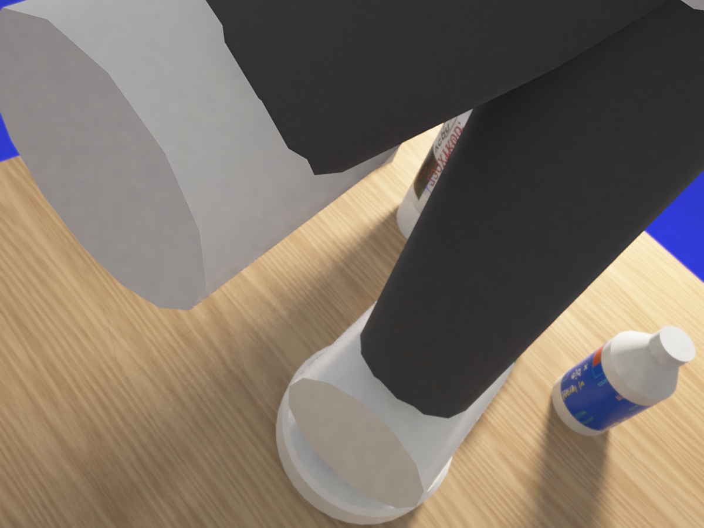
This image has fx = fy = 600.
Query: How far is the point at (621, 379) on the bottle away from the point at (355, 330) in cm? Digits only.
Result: 23.4
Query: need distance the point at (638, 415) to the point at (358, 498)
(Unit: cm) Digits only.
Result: 30.6
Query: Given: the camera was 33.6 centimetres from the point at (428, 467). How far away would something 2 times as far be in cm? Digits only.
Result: 67.2
